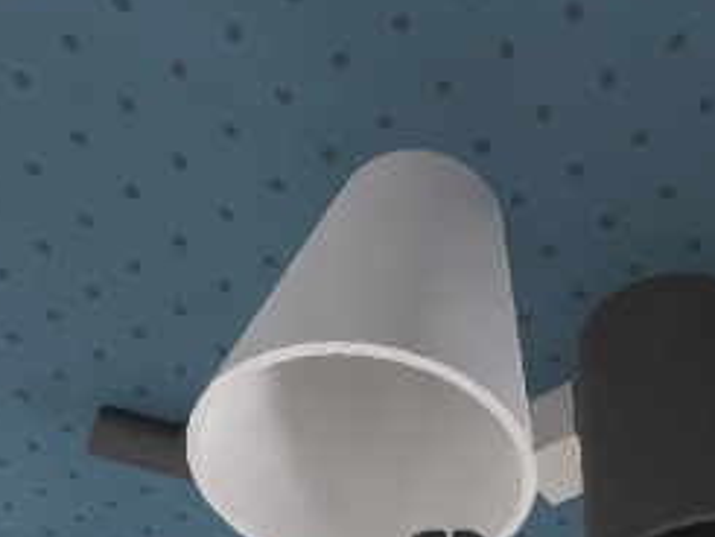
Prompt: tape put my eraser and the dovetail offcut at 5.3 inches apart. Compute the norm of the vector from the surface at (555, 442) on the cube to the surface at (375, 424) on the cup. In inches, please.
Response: It's about 3.1 inches.

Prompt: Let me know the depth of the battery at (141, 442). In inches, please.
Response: It's about 12.9 inches away.

